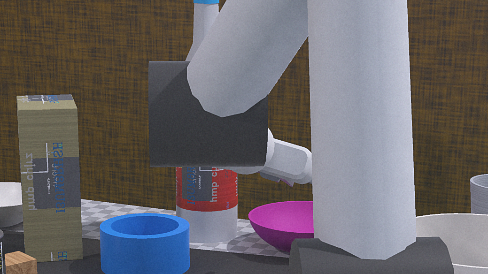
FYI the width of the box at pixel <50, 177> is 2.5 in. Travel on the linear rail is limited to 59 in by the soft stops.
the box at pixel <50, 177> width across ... 2.5 in
